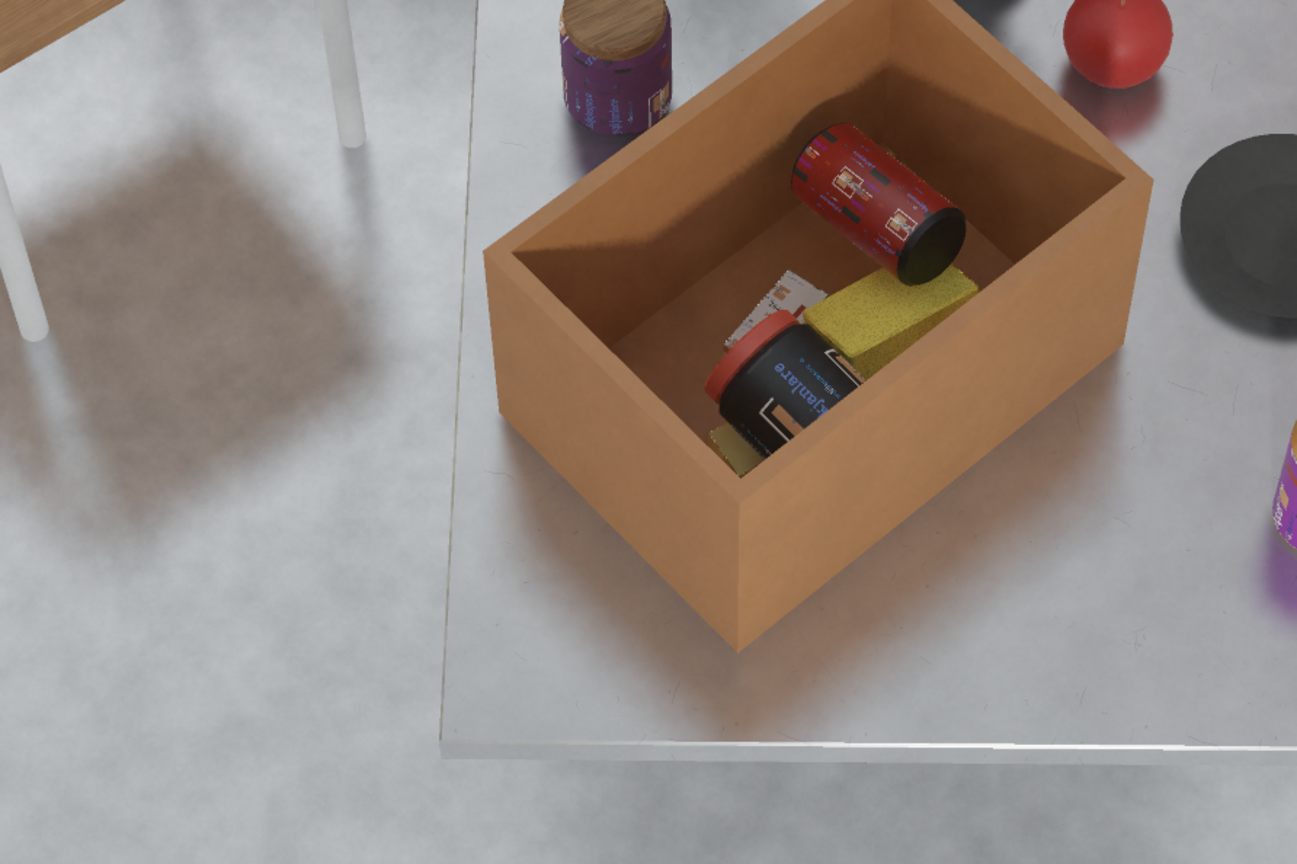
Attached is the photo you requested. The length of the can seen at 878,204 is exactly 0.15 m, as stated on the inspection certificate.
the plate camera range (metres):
3.16
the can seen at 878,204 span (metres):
0.15
